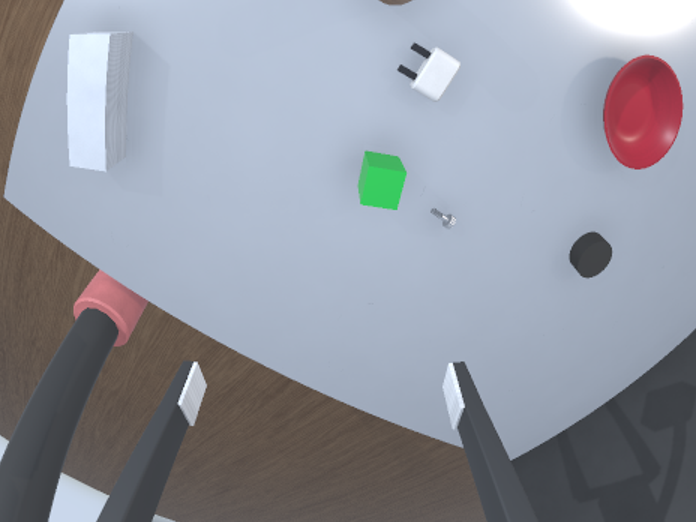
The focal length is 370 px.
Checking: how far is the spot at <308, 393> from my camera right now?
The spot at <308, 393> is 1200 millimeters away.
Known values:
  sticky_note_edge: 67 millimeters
1200 millimeters.
